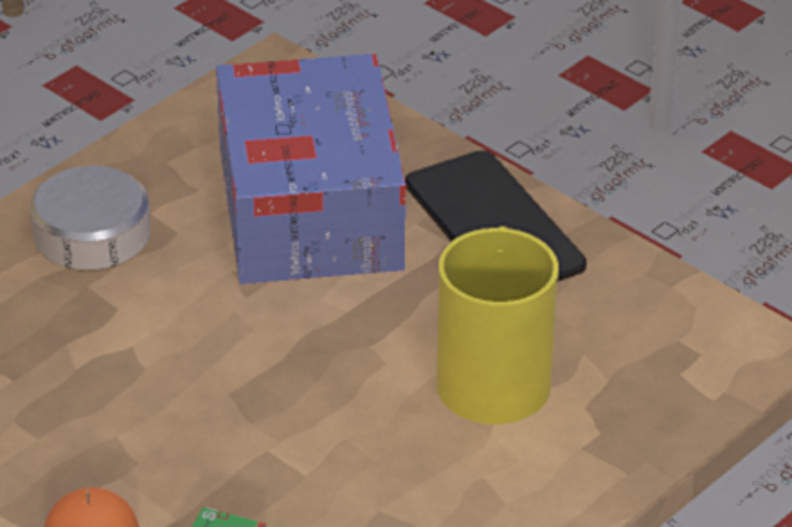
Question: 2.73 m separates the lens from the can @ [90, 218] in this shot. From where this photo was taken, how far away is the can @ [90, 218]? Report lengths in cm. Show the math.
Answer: Depth: about 273.0 cm, as given
So the depth is 273.0 cm.
